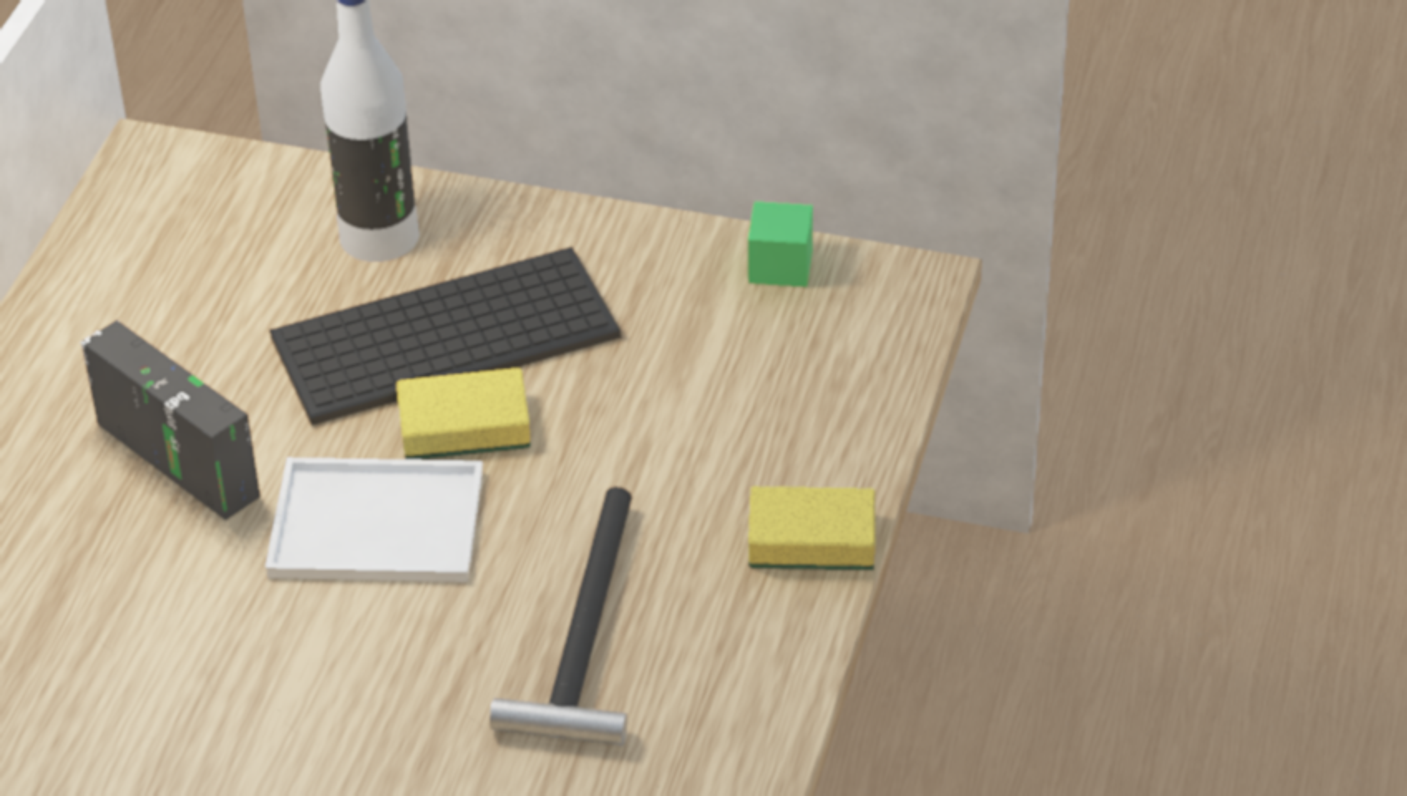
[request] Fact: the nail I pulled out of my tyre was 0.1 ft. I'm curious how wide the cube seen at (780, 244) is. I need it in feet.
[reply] About 0.2 ft across.
